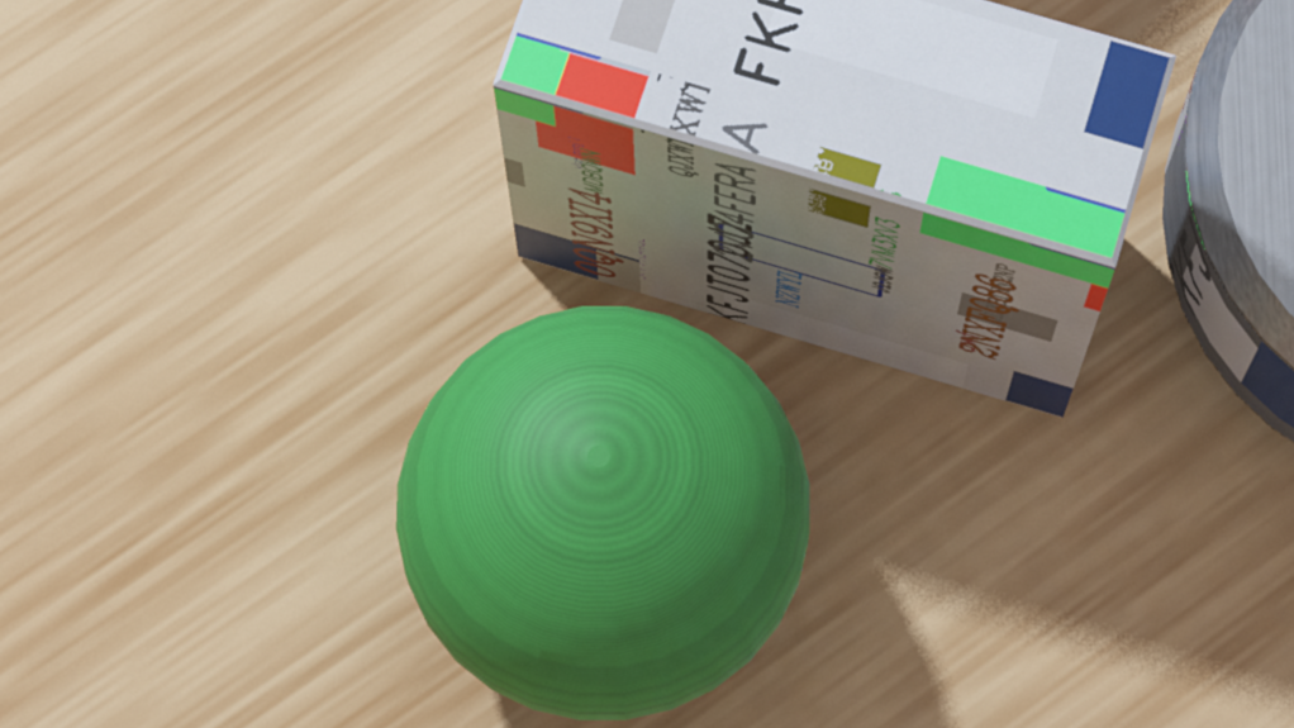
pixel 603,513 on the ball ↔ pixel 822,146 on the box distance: 5.5 cm.
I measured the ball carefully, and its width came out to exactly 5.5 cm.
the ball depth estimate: 45.5 cm.
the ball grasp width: 5.5 cm.
